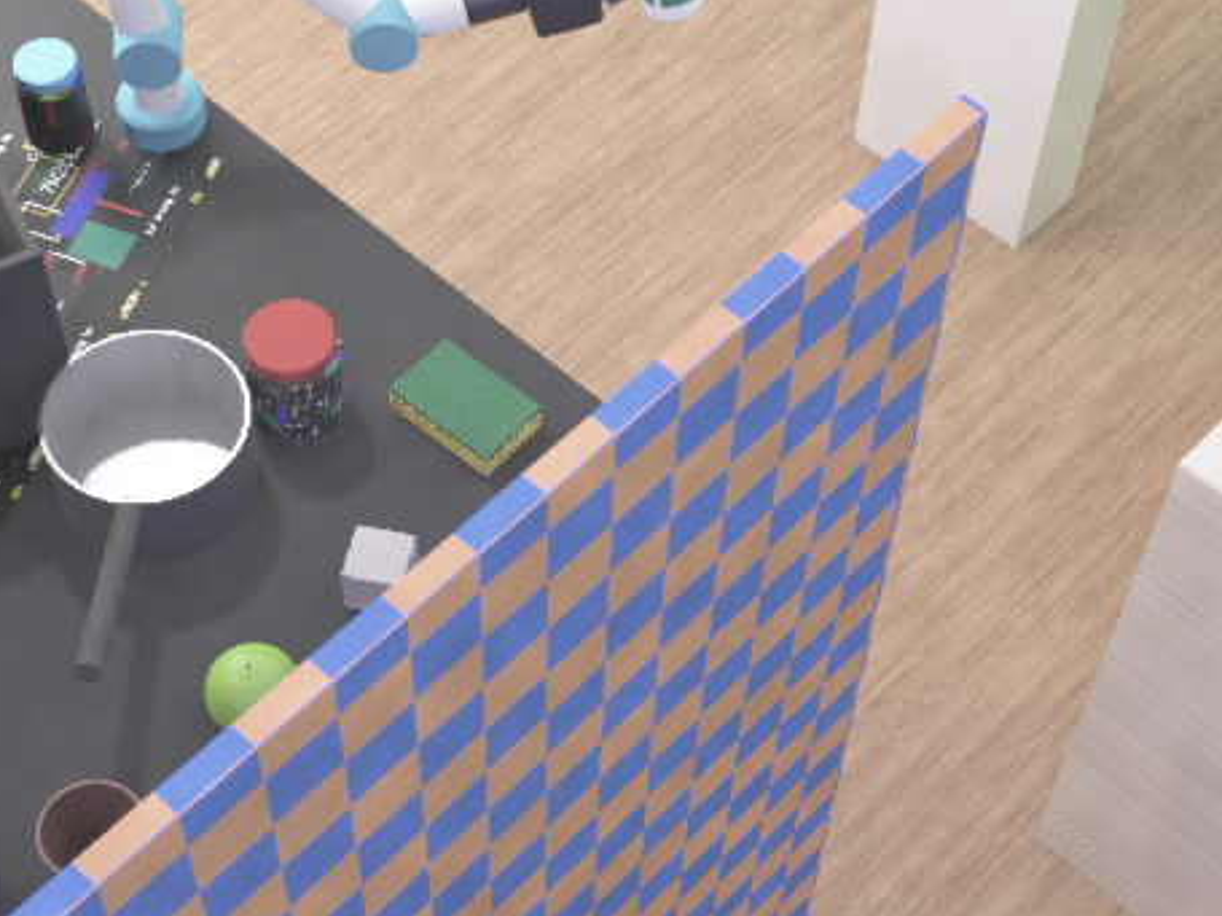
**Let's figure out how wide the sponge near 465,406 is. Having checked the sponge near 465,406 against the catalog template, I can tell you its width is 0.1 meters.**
0.1 meters, as you mentioned.

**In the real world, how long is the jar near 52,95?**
0.13 meters end to end.

